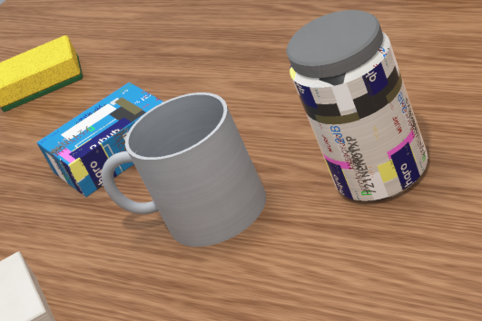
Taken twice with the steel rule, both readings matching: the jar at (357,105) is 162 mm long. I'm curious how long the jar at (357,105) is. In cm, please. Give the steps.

Actual size ≈ 16.2 cm (from the question)
So the length is 16.2 cm.
